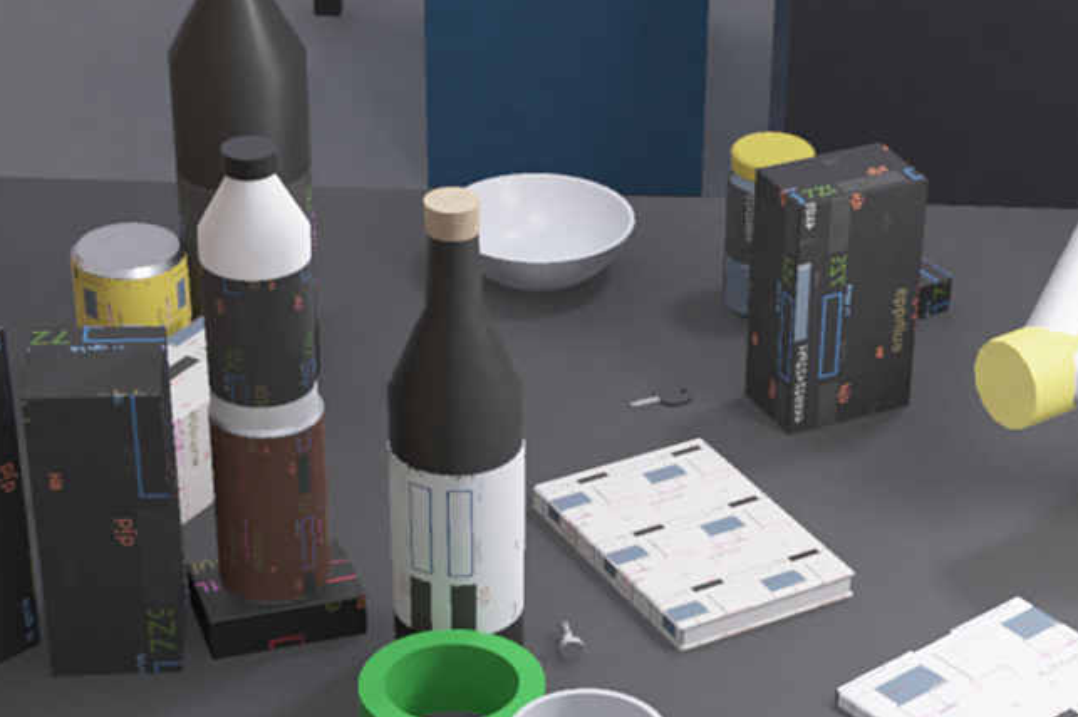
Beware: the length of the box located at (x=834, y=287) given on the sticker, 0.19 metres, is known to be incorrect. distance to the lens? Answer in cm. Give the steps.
Actual size ≈ 18.3 cm
Opposite edges: (829, 424), (842, 152)
Size in pixels = sqrt((842 - 829)^2 + (424 - 152)^2) = 272 px
Focal length ≈ 2960 px
Depth = focal length * actual size / size in pixels = 2960 * 18.3 / 272 = 199.1 cm
